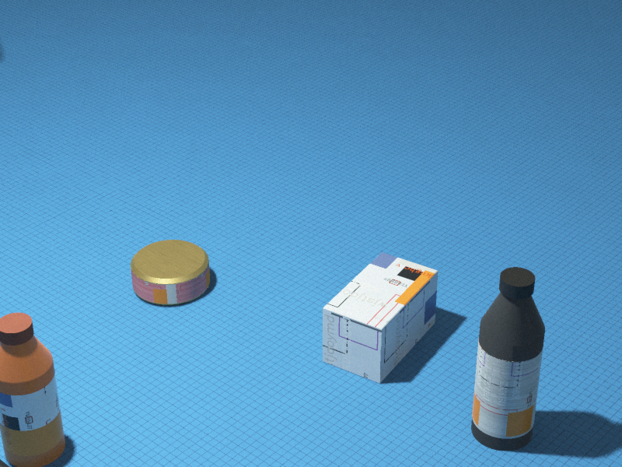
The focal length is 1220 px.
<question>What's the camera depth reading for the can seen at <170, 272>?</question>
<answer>About 1307 mm from the camera.</answer>
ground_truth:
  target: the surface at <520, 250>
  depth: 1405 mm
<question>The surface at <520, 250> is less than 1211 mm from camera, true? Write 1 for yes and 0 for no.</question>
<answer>0</answer>
